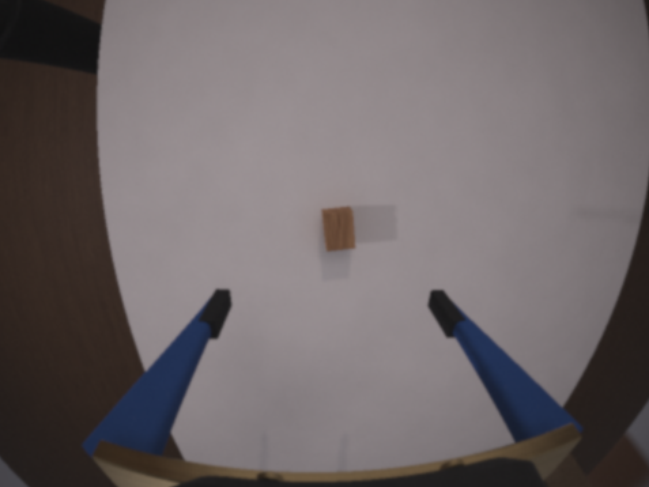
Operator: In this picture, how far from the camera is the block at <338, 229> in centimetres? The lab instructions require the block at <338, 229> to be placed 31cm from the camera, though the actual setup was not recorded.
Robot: ~25.8cm
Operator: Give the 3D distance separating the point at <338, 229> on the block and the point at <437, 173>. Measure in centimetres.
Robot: ~10.7cm
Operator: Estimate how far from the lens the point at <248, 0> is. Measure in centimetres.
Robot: ~20.4cm
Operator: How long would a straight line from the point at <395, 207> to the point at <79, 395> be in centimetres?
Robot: ~200.2cm
